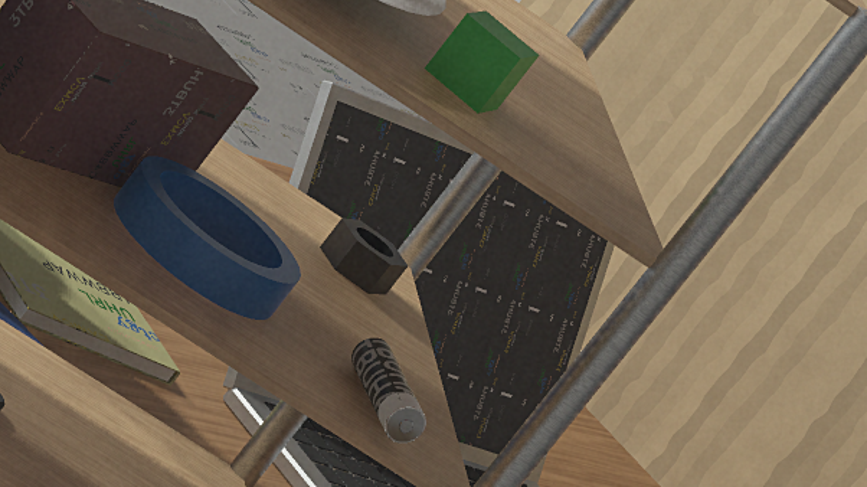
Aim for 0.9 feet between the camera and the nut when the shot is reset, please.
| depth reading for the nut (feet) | 8.1 |
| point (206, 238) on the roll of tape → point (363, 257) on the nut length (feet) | 0.7 |
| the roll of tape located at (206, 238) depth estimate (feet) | 7.5 |
